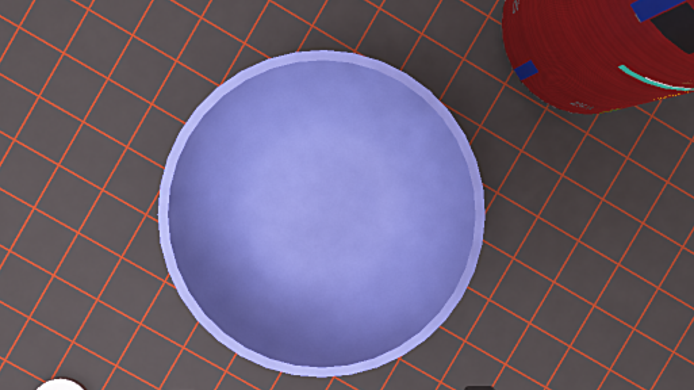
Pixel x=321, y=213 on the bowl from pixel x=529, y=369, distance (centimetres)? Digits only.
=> 10.1
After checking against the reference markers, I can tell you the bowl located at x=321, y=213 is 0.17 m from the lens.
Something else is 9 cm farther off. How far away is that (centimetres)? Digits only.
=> 26
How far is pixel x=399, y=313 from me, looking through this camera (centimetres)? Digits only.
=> 15.7
